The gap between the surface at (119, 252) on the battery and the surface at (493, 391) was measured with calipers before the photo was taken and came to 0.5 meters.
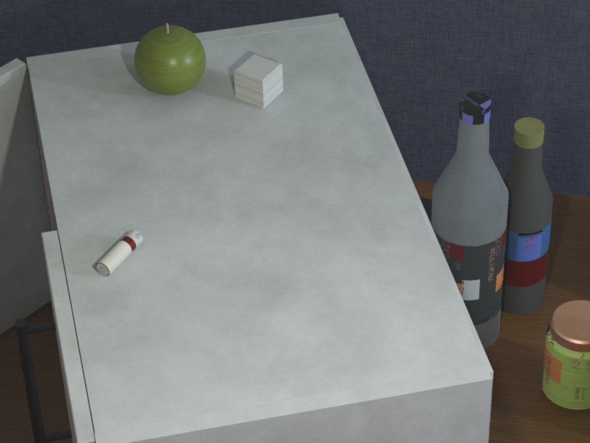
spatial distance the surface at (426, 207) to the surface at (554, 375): 0.3 meters
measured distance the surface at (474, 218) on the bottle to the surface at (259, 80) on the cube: 0.3 meters
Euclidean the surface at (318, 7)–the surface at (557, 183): 0.4 meters
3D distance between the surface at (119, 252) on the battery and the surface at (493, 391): 0.5 meters
